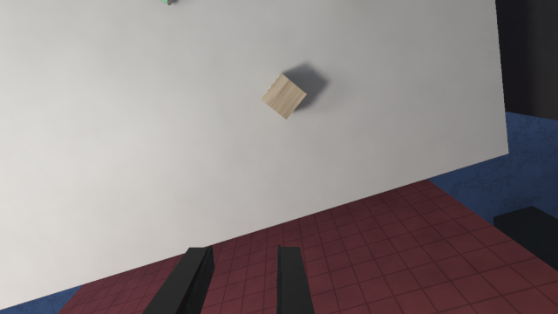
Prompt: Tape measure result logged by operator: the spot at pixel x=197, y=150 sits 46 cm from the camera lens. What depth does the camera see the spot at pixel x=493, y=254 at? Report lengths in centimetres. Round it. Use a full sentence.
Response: The camera sees the spot at pixel x=493, y=254 at a depth of 54 cm.

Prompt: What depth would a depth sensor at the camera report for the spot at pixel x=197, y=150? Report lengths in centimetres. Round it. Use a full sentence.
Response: Seen from the camera, the spot at pixel x=197, y=150 lies at a depth of 46 cm.

